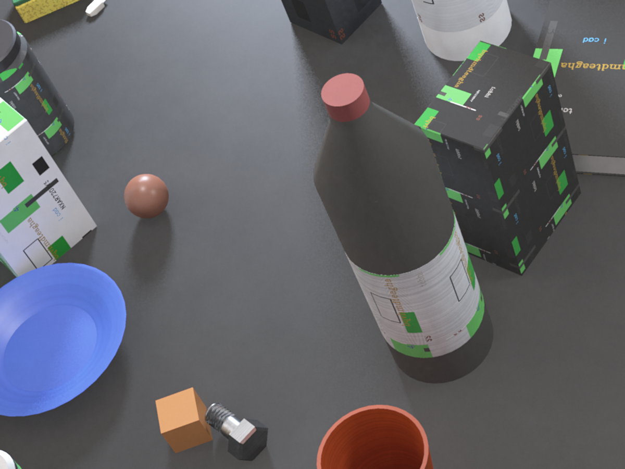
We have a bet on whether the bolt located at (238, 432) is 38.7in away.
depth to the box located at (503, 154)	43.7in
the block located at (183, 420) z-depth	46.4in
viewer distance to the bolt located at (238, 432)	45.6in
